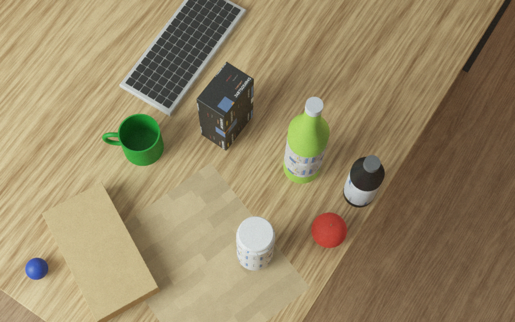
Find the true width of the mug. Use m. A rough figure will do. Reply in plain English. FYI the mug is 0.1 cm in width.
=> Roughly 0.1 metres. The 0.1 cm figure must have the wrong number or unit.
